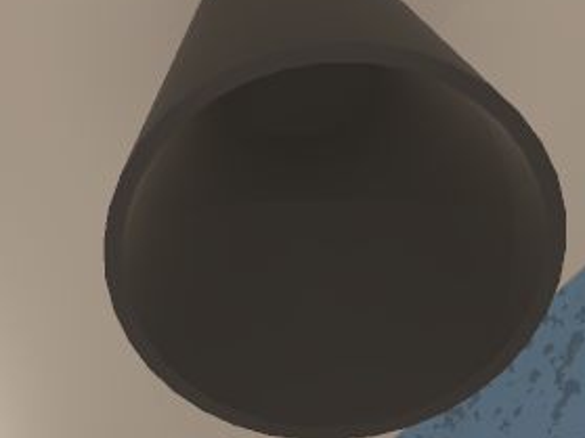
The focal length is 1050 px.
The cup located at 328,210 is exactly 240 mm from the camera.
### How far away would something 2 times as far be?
That would be 480 mm.

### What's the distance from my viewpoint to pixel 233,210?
That's 232 mm.

